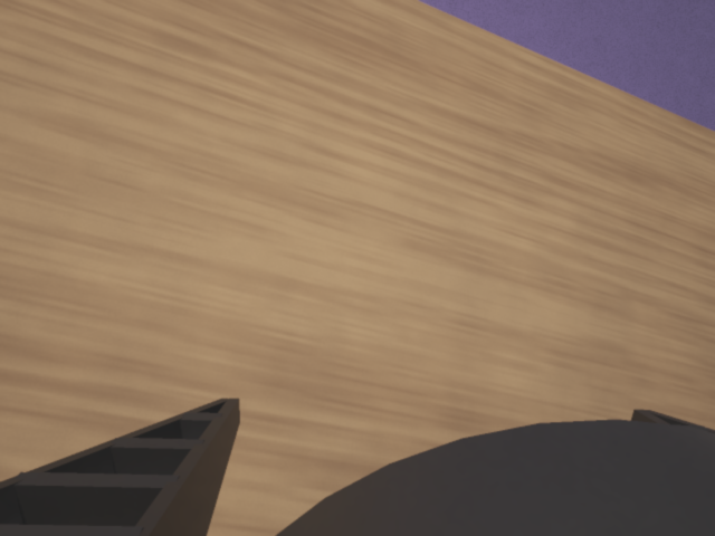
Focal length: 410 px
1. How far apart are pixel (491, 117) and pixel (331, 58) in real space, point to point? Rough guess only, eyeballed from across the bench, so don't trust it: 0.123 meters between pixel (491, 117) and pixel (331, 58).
0.109 meters
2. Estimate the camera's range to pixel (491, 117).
0.265 meters
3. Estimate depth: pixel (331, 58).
0.24 meters
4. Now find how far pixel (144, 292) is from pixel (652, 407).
0.285 meters
